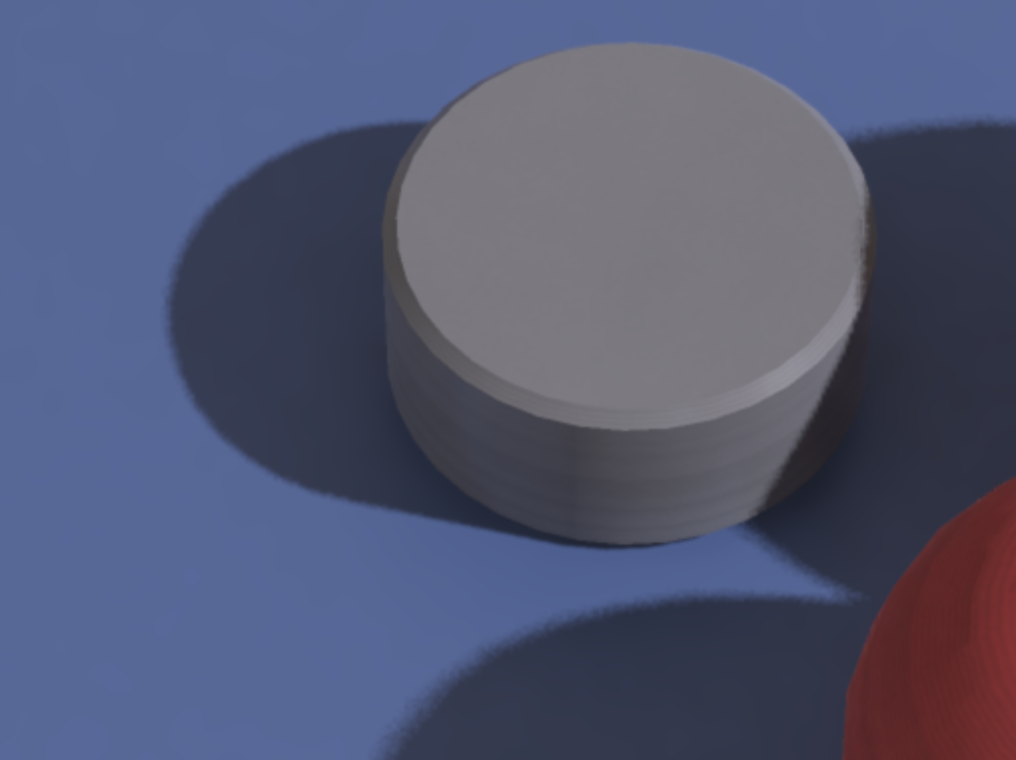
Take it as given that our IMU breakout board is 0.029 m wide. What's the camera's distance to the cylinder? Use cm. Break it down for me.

Actual size: about 4.8 cm
Endpoints: (386, 293), (871, 293)
Size in the image = 871 - 386 = 485 px
Focal length: about 5860 px
Distance = focal length * actual size / size in the image = 5860 * 4.8 / 485 = 58.0 cm
